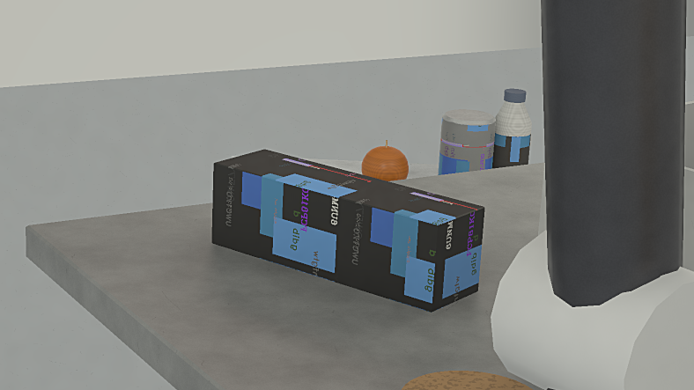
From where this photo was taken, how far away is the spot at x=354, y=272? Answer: 1.18 m
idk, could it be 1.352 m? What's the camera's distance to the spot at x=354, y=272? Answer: 1.18 m
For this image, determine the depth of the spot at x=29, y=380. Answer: 3.109 m
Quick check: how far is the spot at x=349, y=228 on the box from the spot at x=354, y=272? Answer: 0.034 m
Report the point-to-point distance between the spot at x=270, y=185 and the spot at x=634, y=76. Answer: 0.554 m
